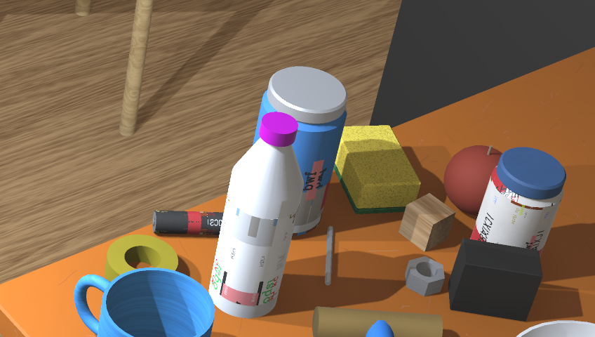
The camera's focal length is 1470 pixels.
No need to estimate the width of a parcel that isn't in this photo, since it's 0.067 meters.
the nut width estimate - 0.03 meters
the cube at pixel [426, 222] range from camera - 1.38 meters
